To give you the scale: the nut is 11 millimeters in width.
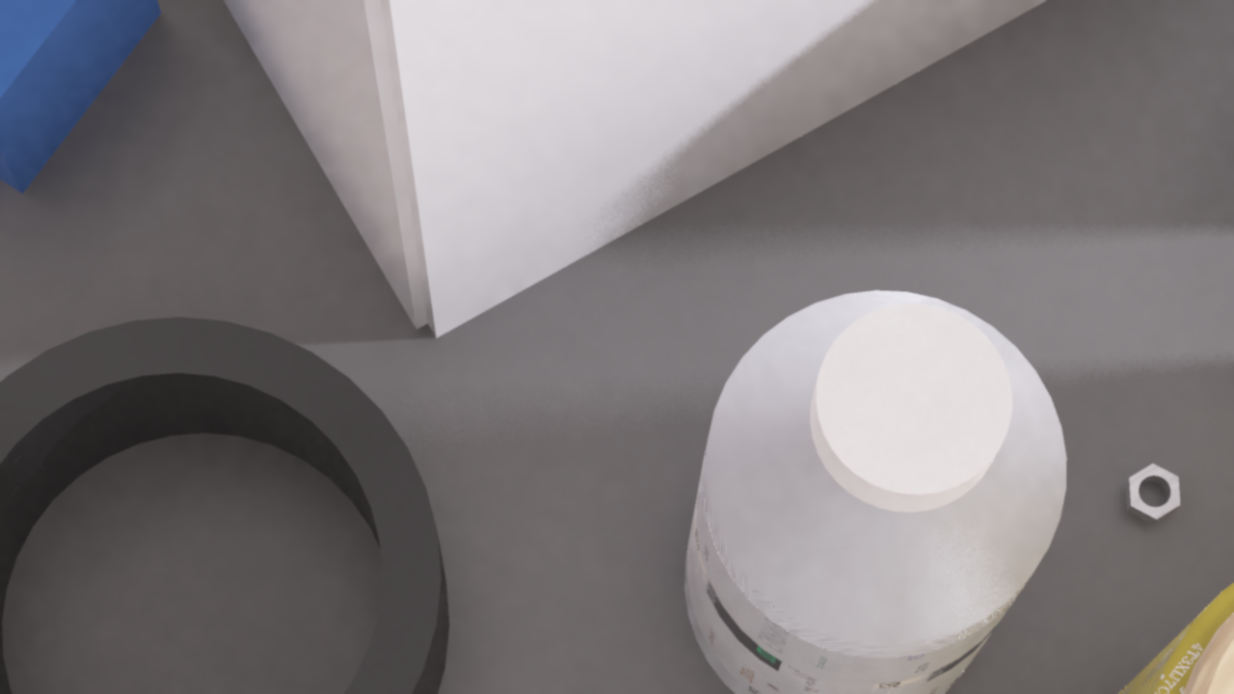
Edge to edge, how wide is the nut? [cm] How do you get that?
Real size ≈ 1.1 cm, as given
Answer: 1.1 cm
